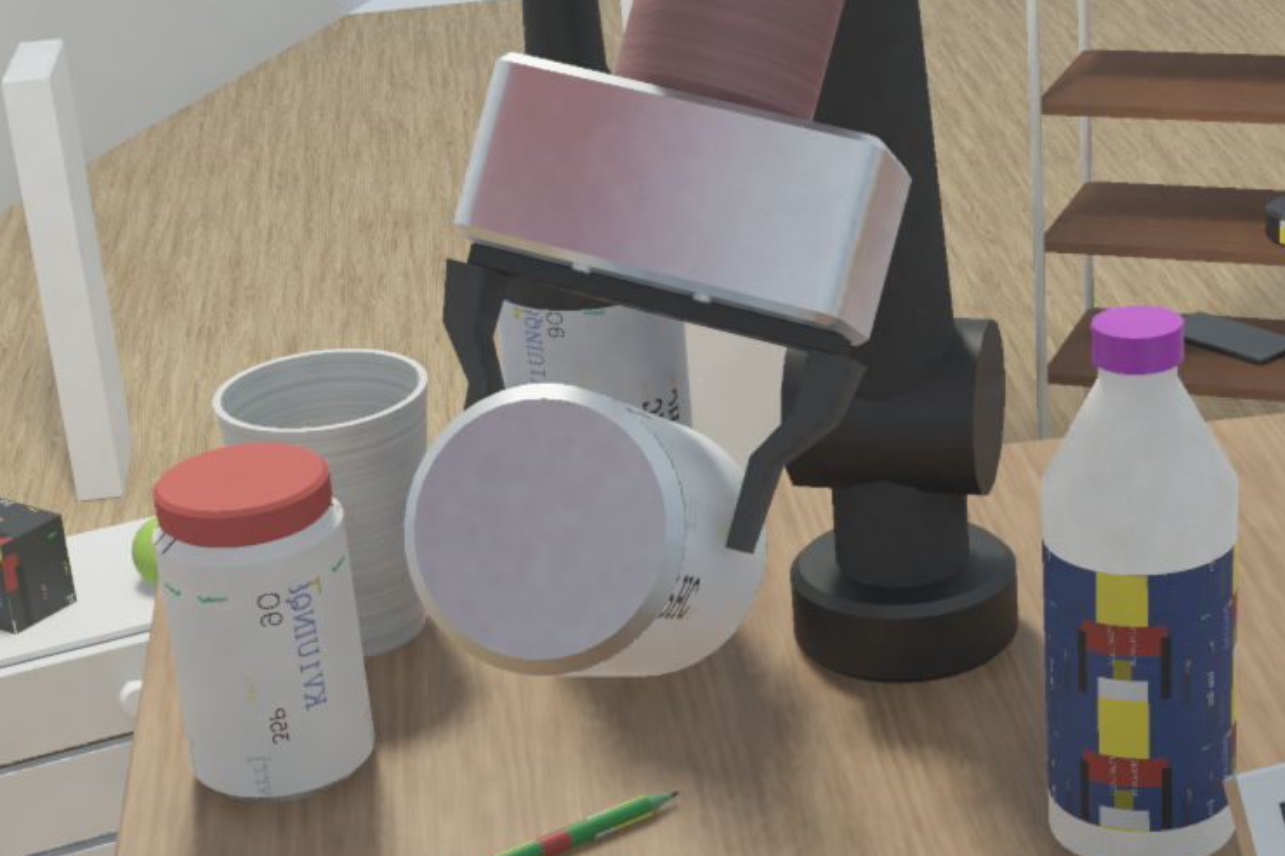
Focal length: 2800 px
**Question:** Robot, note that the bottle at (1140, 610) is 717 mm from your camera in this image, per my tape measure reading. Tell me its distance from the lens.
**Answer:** 717 mm

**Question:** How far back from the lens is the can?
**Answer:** 536 mm

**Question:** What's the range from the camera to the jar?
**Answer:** 789 mm

